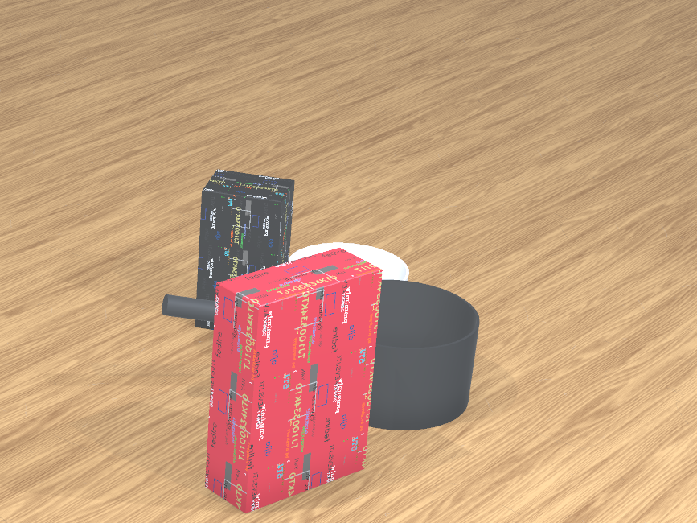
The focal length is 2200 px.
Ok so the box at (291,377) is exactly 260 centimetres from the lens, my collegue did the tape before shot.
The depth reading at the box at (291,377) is 260 centimetres.
